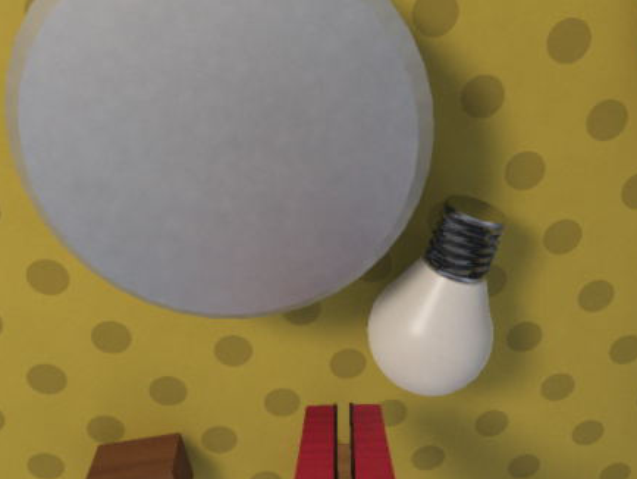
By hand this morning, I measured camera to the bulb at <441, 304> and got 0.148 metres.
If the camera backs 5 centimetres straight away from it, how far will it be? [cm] 19.8
